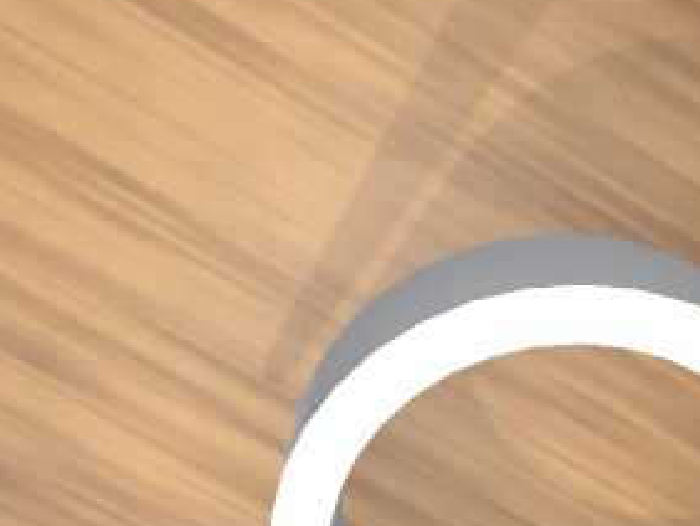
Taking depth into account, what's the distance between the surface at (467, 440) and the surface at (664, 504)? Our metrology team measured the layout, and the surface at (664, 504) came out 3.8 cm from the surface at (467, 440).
The stated value is 3.8 cm.
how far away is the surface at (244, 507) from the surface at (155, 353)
I get 3.4 cm.
